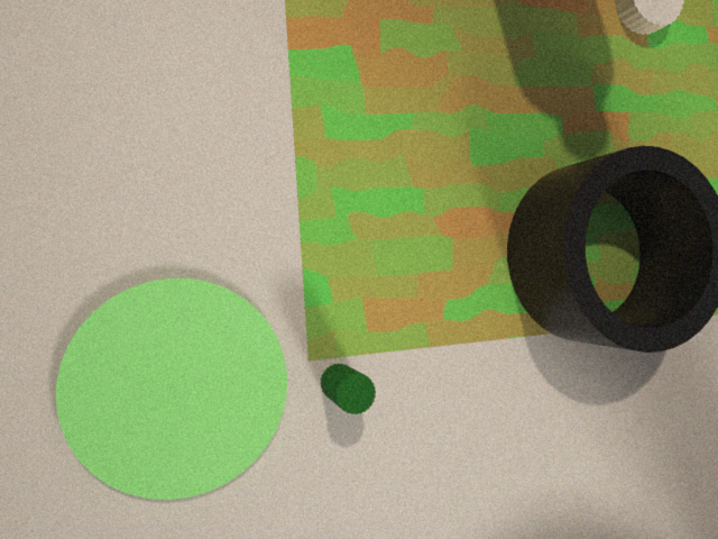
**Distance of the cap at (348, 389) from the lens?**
around 247 millimeters

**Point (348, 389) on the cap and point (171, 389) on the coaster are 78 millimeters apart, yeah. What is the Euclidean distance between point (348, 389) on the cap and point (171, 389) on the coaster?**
78 millimeters

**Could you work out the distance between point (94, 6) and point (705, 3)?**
around 344 millimeters

